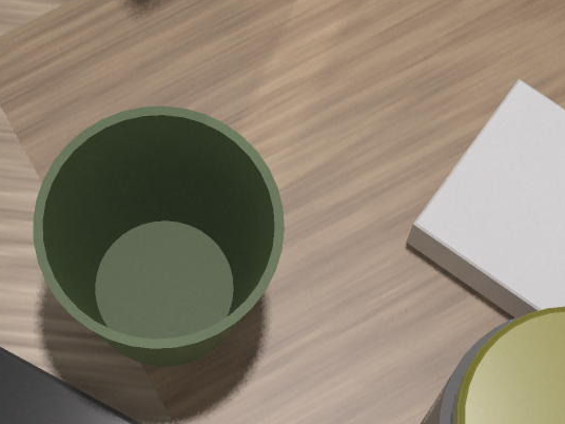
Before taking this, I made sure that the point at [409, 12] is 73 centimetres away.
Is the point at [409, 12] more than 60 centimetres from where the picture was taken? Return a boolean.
True
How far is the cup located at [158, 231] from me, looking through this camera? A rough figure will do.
70 centimetres
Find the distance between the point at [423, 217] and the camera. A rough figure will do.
68 centimetres
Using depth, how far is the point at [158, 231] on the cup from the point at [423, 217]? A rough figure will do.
10 centimetres
